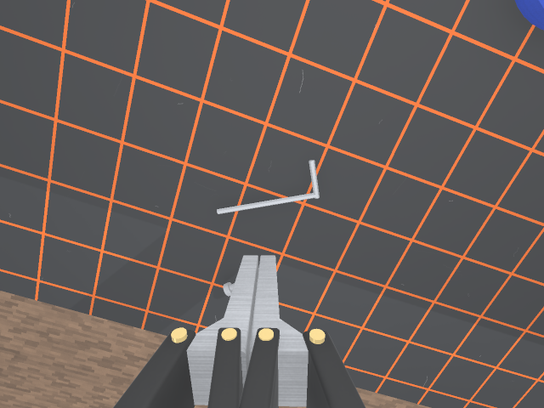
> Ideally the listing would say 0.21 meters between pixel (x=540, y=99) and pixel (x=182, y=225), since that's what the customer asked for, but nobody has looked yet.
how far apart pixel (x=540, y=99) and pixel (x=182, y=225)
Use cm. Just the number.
28.8
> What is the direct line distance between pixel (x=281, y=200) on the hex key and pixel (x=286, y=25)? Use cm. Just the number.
12.4
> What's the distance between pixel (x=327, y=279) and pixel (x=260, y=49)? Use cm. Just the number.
19.4
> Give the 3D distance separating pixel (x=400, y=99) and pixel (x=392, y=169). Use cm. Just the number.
5.2
